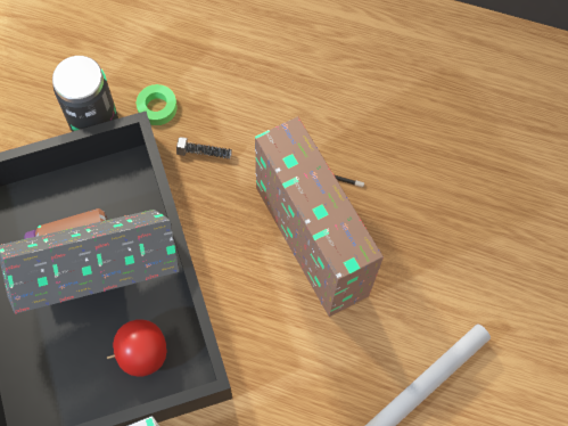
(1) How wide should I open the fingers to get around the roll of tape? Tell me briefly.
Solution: roughly 0.057 m
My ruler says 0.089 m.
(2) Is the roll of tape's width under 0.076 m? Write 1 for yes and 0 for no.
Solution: 0
